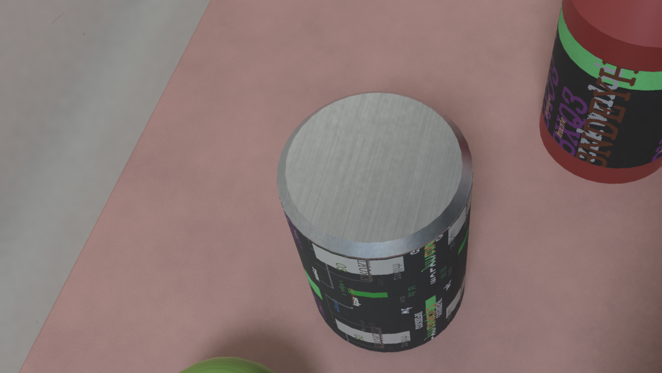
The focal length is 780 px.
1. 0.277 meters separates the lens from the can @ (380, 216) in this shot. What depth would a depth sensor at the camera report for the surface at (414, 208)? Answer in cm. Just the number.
27.7
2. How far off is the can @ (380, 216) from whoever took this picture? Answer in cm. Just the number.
27.7
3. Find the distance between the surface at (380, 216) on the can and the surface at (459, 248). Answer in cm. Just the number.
4.6
